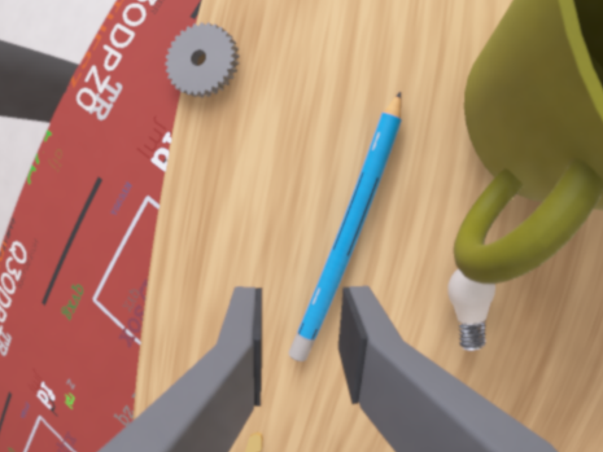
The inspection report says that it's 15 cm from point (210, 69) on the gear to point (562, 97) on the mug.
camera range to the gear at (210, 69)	18 cm
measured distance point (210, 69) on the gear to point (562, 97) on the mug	15 cm
